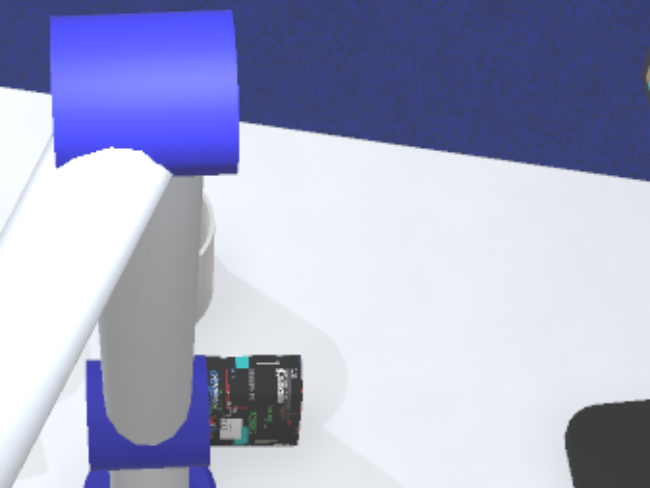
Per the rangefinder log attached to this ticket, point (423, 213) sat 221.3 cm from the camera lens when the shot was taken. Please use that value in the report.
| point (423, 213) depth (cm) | 221.3 |
